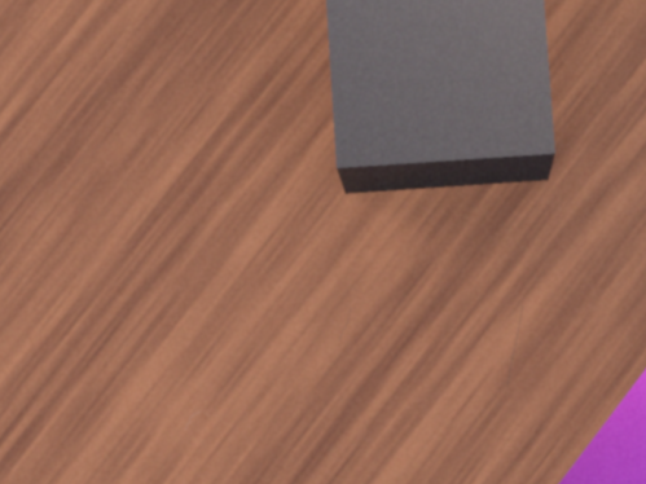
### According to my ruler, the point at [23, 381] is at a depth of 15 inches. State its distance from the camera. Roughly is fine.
15 inches

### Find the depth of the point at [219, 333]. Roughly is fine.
15 inches

